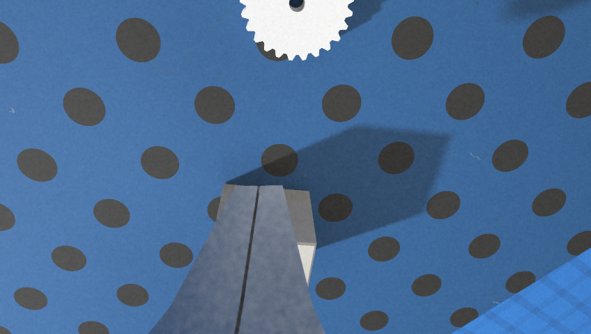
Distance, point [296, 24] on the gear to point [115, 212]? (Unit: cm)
12.8

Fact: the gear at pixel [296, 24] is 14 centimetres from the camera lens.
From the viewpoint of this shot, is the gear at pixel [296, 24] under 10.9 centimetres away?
no

